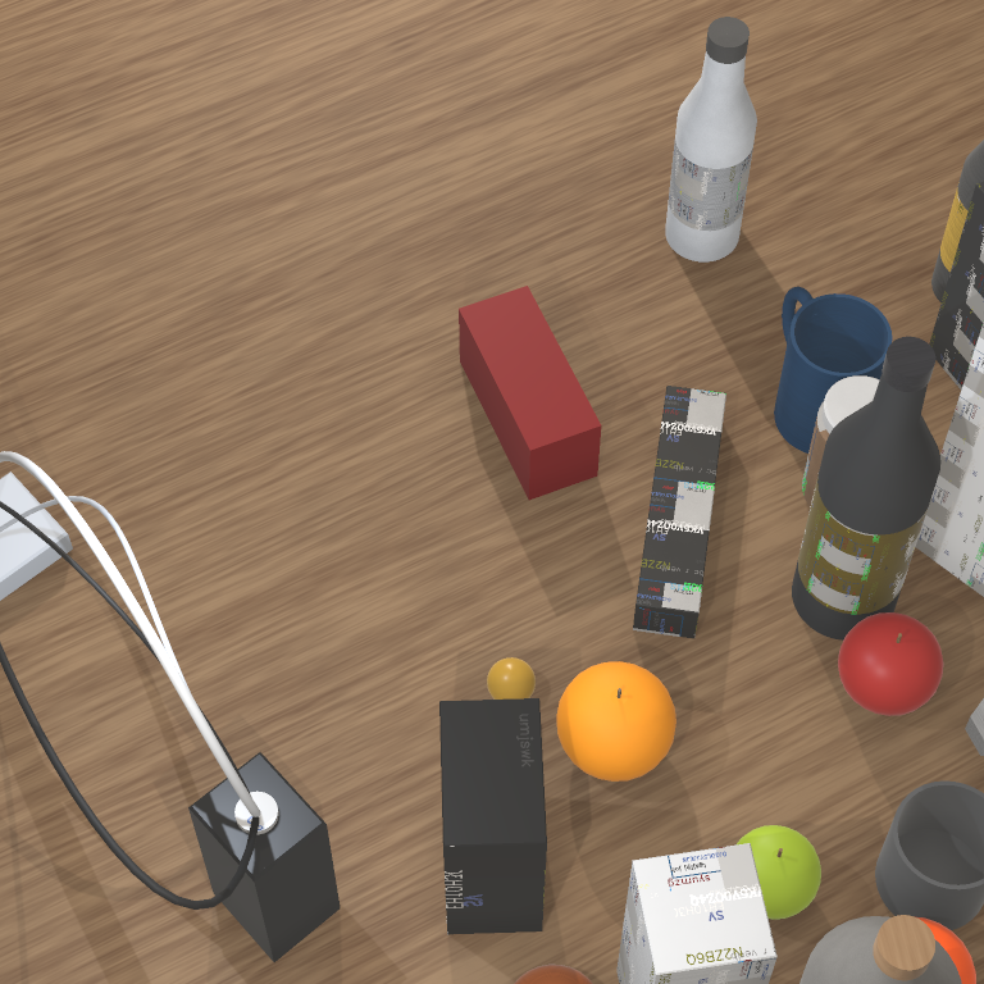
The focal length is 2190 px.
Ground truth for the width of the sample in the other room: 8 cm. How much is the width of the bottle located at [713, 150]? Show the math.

Depth ~ 165.1 cm
Endpoints: (676, 133), (752, 144)
Apparent size = sqrt((752 - 676)**2 + (144 - 133)**2) = 77 px
Physical size = depth * apparent size / focal length = 165.1 * 77 / 2190 = 5.8 cm
